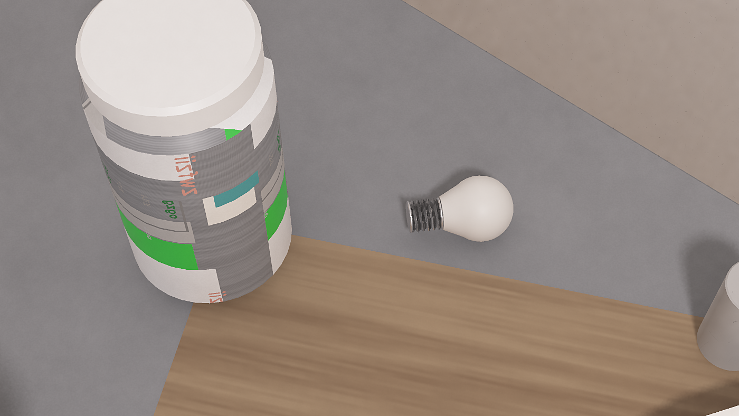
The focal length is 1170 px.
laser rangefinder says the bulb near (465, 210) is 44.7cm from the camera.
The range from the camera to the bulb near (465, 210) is 44.7cm.
